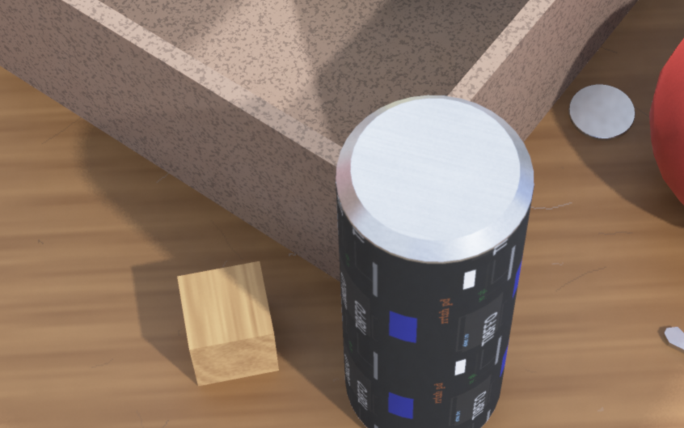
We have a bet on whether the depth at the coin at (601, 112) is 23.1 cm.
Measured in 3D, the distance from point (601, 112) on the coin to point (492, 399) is 13.6 cm.
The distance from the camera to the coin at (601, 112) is 56.3 cm.
